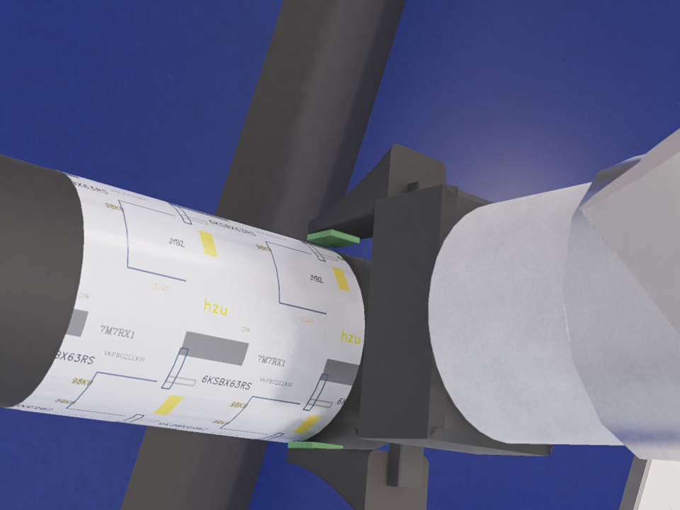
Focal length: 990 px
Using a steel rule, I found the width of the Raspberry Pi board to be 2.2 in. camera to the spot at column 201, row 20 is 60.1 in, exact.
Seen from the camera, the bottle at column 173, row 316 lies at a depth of 12 in.
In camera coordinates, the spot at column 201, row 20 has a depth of 60.1 in.
